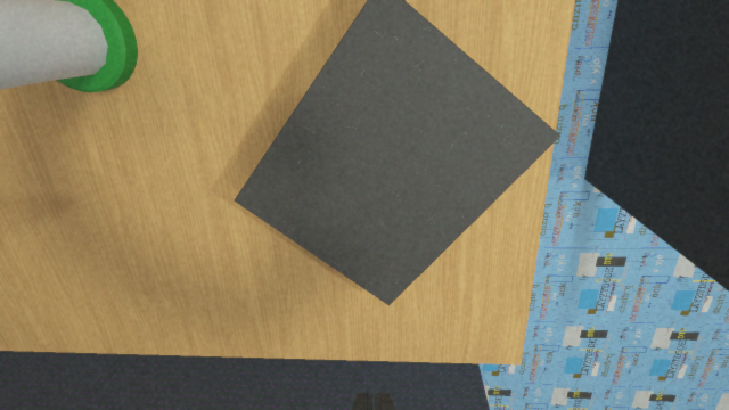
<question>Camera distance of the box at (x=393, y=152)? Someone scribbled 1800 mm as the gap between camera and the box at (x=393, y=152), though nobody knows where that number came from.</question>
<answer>332 mm</answer>
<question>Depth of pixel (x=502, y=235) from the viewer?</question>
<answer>401 mm</answer>
